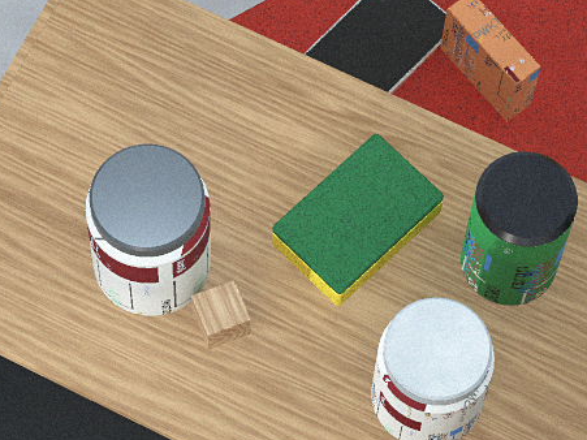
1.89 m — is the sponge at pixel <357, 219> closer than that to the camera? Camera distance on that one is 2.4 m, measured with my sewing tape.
No
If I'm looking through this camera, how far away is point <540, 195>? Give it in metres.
Approx. 2.28 m
